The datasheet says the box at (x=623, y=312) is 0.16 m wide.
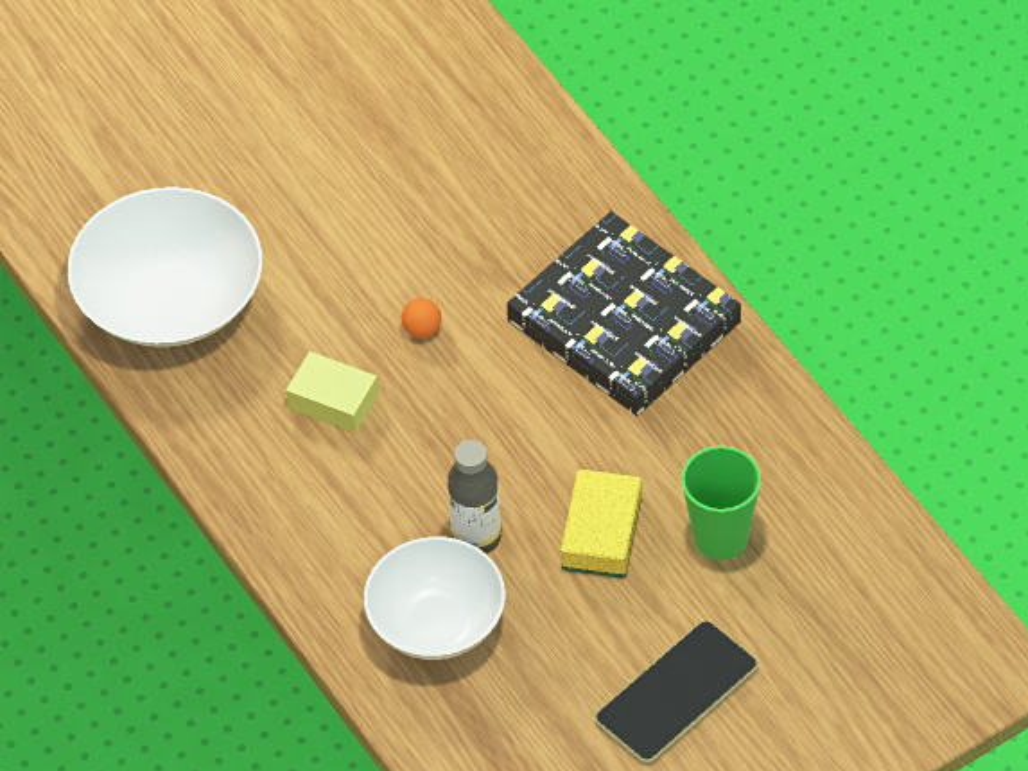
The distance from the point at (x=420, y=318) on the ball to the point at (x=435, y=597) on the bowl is 0.28 m.
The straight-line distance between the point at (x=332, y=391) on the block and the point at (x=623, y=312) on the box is 0.27 m.
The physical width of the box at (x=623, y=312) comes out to 0.16 m.
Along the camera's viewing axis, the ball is 4.12 m out.
